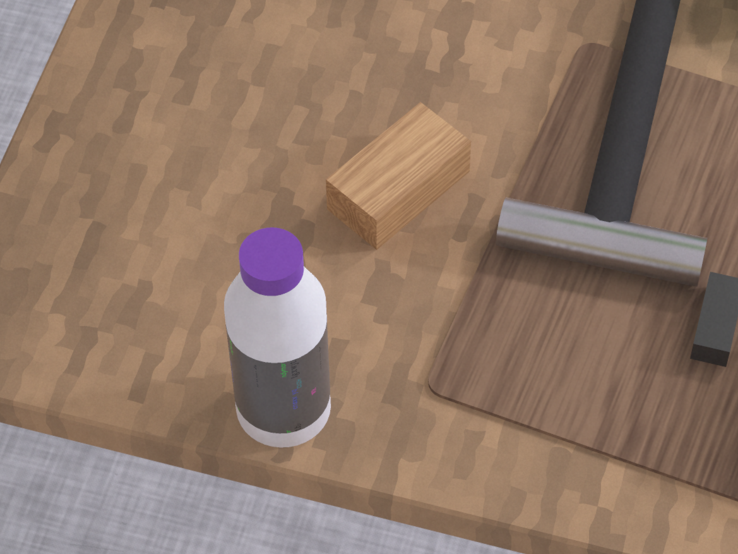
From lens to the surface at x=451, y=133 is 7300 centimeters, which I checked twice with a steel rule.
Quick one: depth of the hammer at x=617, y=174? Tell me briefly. Approximately 118.1 centimeters.
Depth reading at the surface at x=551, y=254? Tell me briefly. The surface at x=551, y=254 sits about 117.1 centimeters away.
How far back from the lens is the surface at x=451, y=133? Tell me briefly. I think there's been a mix-up: it looks like 119.6 centimeters, not 7300 centimeters.
